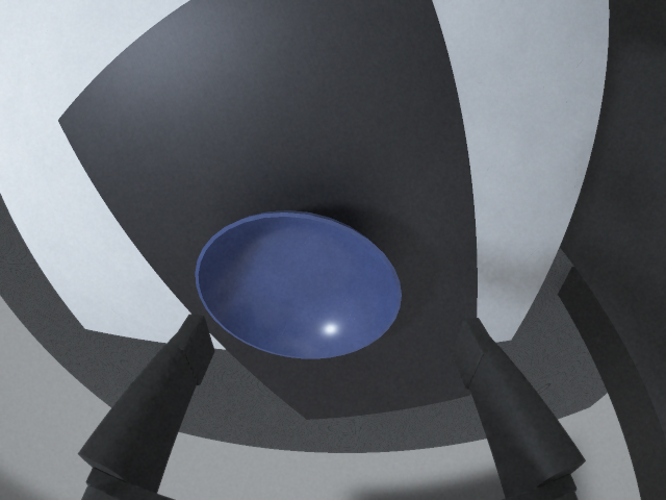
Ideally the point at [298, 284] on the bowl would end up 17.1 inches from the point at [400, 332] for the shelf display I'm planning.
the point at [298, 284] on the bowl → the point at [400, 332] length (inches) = 5.4
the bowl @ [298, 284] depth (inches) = 10.9
